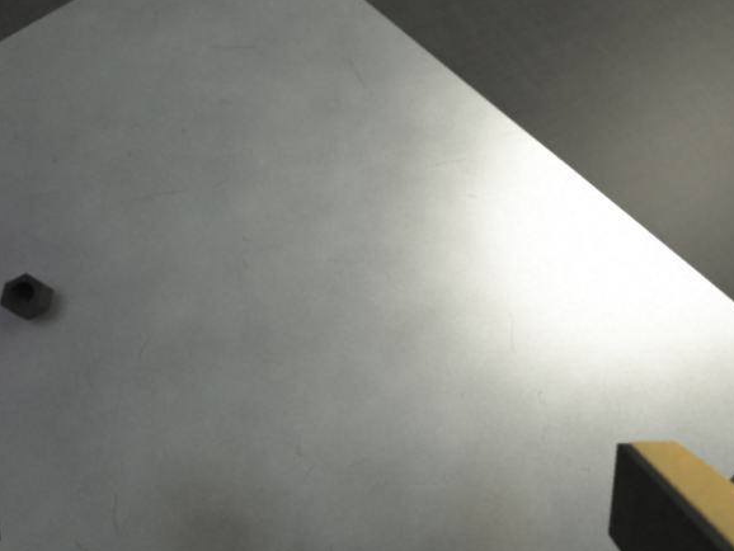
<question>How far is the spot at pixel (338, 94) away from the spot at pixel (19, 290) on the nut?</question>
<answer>5.3 inches</answer>
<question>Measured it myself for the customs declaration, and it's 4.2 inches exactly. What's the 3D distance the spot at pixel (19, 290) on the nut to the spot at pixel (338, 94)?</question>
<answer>4.2 inches</answer>
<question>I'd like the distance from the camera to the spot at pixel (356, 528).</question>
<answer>4.7 inches</answer>
